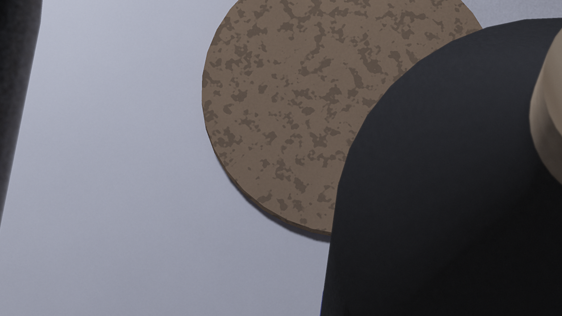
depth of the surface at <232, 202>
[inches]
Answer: 25.3 inches
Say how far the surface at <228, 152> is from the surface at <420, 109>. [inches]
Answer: 10.3 inches
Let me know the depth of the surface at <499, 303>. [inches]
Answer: 14.2 inches
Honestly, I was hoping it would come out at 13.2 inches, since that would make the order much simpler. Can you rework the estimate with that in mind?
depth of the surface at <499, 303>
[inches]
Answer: 14.2 inches
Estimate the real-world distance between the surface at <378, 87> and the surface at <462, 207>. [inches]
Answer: 11.5 inches
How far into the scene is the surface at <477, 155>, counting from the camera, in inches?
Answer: 14 inches
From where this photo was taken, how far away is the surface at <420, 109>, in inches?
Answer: 15.1 inches
